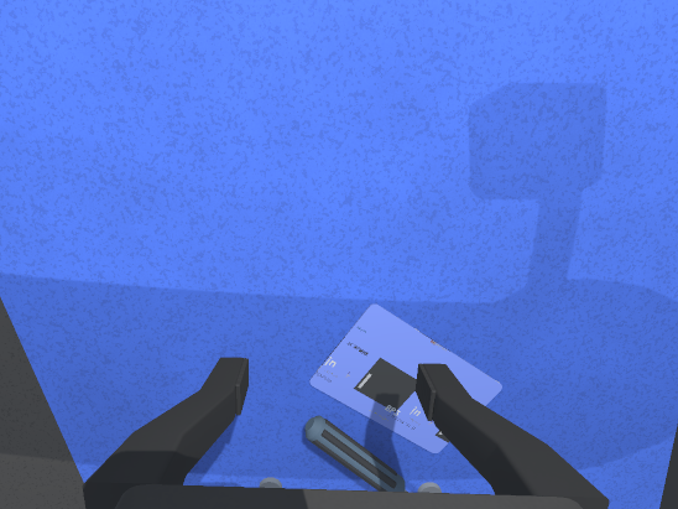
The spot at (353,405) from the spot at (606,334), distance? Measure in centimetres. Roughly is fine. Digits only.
13
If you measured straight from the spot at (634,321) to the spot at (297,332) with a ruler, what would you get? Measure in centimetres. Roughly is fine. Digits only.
17
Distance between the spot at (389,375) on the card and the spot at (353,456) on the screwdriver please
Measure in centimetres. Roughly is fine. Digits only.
4
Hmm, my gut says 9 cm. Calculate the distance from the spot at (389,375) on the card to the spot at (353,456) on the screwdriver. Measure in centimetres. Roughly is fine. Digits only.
4
